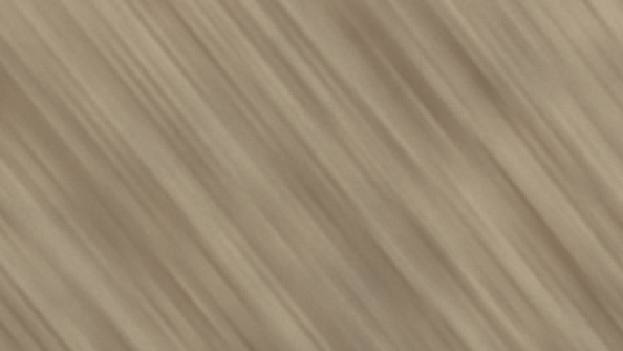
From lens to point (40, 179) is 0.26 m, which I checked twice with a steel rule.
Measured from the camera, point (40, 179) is 0.26 m away.
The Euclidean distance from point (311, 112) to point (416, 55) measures 0.031 m.
